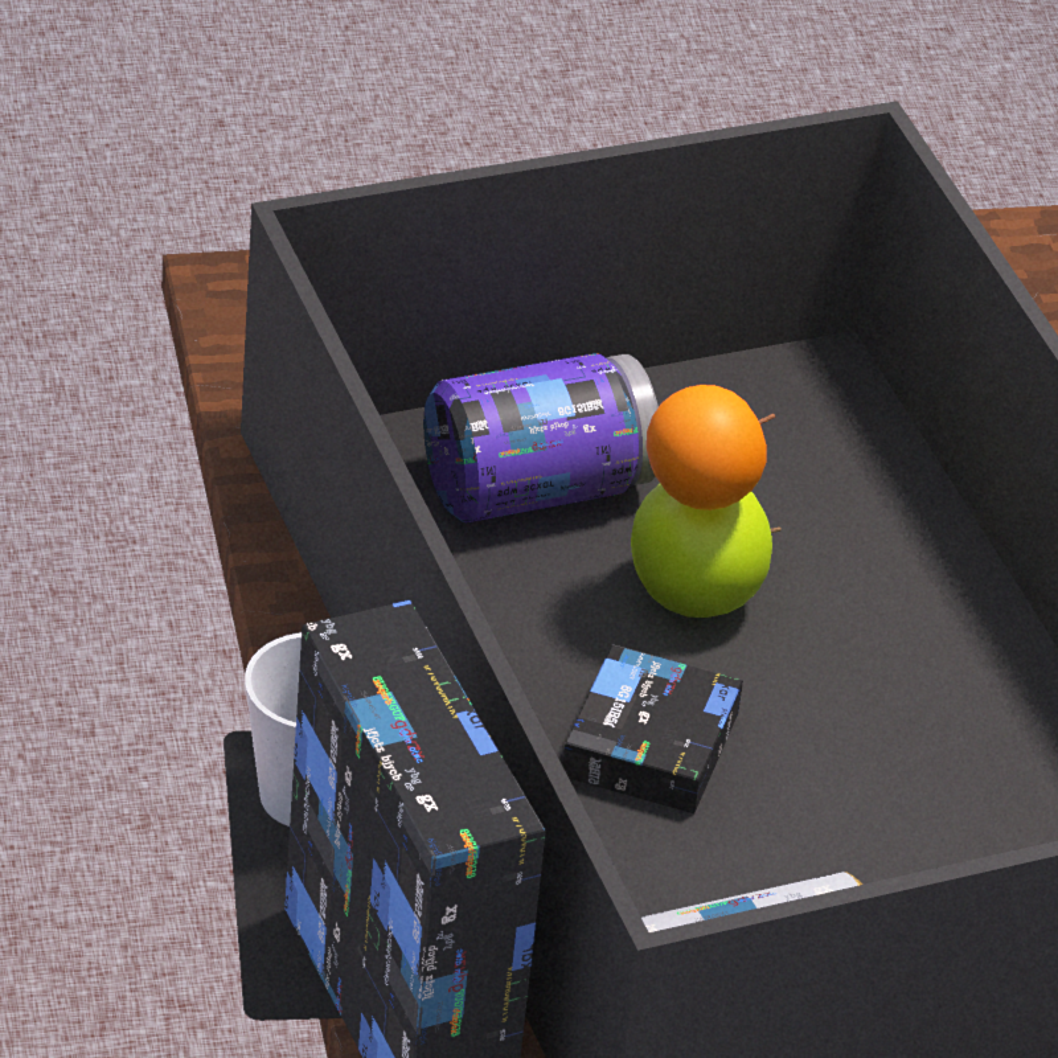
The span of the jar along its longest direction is 0.13 meters.
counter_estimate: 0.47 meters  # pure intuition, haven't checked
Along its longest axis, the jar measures 0.13 meters.
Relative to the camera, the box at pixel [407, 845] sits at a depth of 2.28 meters.
